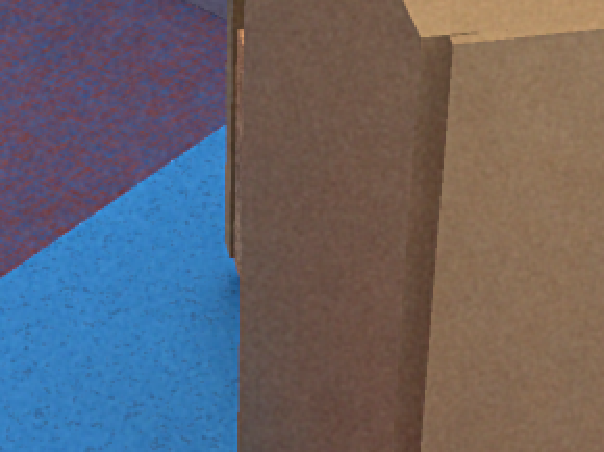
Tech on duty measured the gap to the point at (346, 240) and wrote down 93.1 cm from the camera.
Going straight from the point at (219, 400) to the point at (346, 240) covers 41.4 cm.
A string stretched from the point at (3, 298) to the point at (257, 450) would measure 26.1 cm.
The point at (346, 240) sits 93.1 cm from the camera.
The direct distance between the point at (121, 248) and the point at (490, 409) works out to 58.6 cm.
